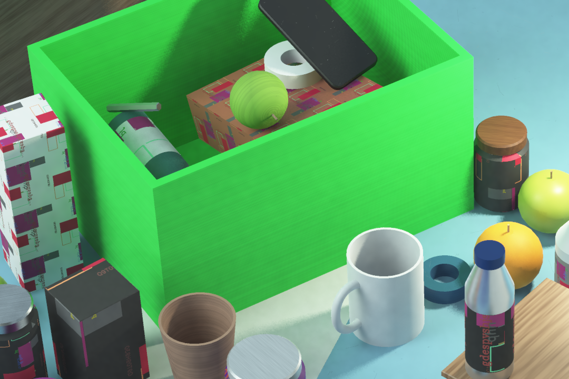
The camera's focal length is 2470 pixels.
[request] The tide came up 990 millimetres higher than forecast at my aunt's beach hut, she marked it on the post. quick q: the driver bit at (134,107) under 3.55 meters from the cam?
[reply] yes
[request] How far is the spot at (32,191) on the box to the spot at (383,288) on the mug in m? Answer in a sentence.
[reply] Measured in 3D, the distance from the spot at (32,191) on the box to the spot at (383,288) on the mug is 0.4 meters.
